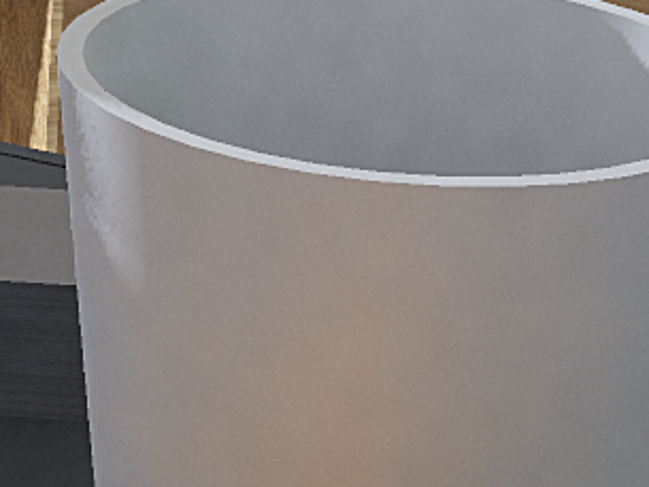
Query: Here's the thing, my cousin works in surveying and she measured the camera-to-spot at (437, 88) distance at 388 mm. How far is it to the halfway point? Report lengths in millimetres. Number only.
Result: 194
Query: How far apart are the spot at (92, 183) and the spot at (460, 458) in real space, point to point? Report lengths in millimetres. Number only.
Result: 44
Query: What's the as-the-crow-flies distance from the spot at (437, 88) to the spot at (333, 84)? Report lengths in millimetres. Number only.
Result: 11
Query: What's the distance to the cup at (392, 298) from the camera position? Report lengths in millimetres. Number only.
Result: 328
